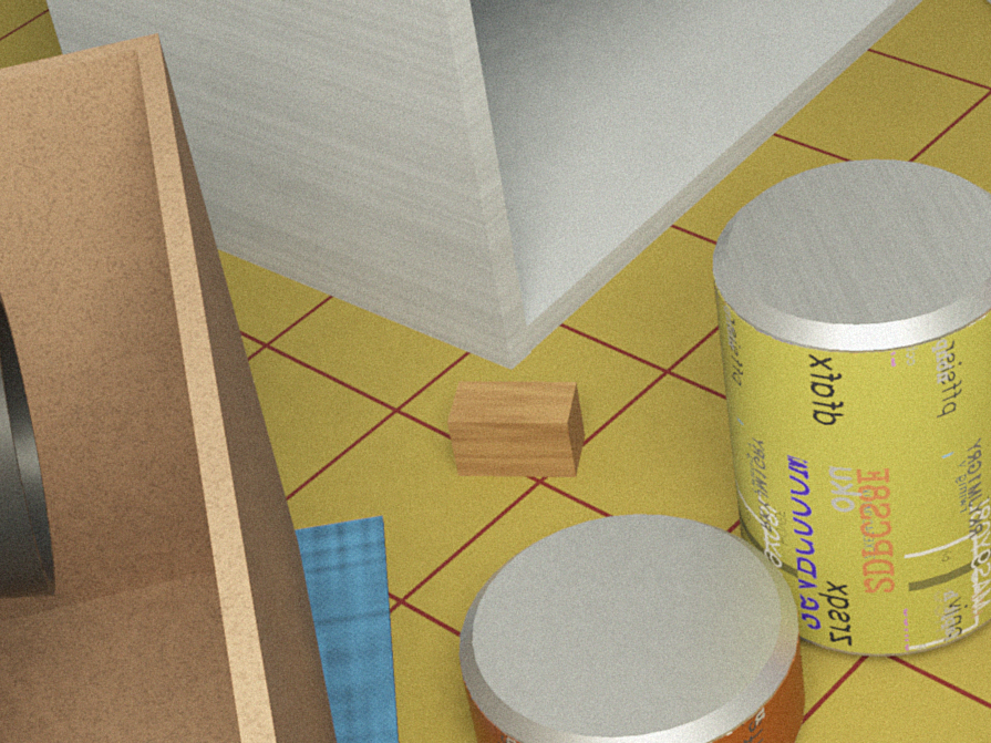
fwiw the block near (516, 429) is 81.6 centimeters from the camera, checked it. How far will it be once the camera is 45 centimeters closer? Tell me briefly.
That would be 36.6 centimeters.
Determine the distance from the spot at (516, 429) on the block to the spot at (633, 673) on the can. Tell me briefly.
I get 14.5 centimeters.
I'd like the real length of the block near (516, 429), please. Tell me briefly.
4.8 centimeters end to end.
